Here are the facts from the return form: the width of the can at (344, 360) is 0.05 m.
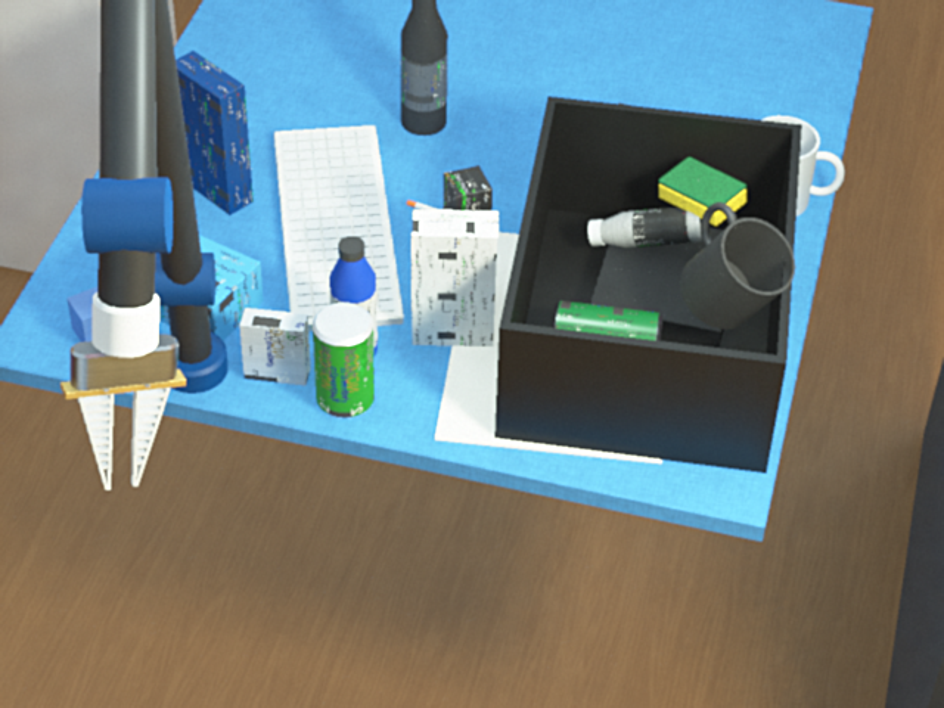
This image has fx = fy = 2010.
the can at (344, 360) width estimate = 0.05 m
